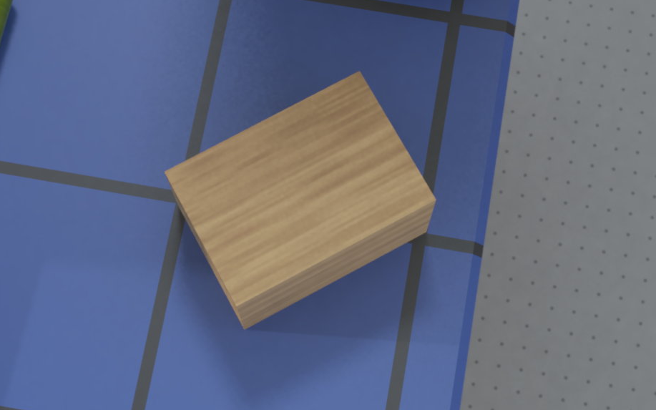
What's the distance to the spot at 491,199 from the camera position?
About 1196 mm from the camera.
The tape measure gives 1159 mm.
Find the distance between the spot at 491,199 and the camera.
Depth: 1159 mm.
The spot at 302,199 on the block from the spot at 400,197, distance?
I get 17 mm.
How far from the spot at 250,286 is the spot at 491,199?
952 mm
